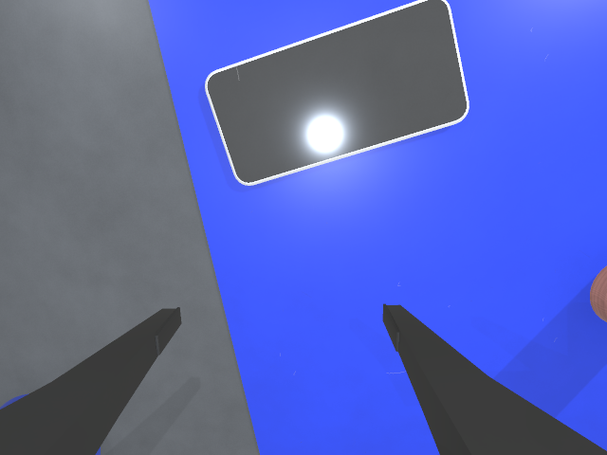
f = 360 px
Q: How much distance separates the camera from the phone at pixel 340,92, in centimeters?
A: 21.2
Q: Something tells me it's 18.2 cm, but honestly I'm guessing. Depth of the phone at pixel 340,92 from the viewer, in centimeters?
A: 21.2
